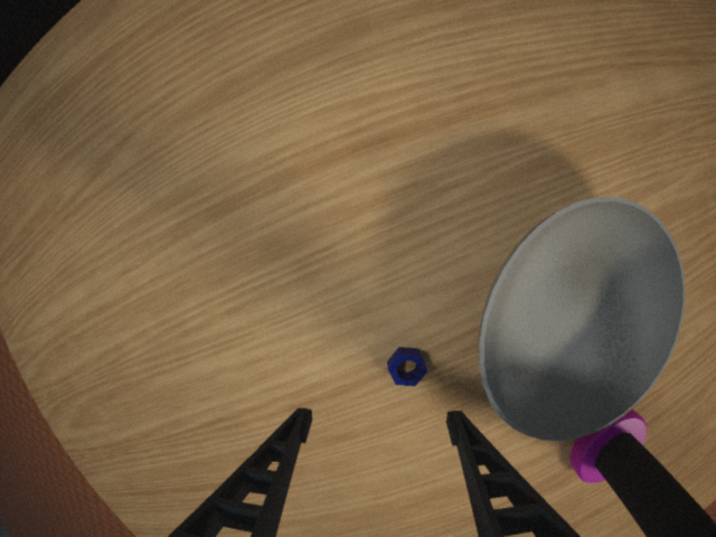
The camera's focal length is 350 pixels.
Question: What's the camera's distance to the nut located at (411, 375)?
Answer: 25.3 centimetres

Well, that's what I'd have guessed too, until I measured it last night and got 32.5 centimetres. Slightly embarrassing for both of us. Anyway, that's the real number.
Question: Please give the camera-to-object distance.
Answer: 32.5 centimetres

